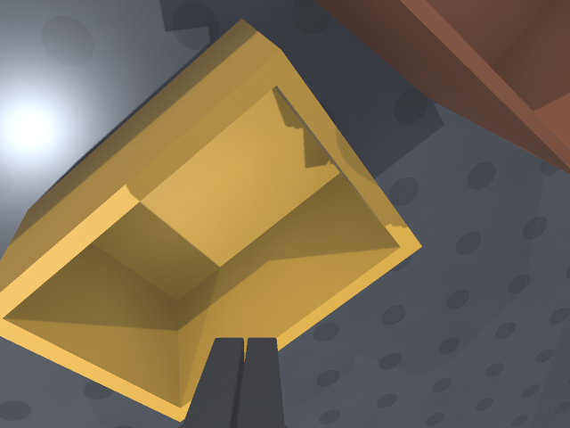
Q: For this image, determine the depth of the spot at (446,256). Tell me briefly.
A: It's about 24.6 centimetres away.
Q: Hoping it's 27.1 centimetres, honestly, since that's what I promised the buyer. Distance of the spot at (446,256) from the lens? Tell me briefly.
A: Roughly 24.6 centimetres from the viewpoint.
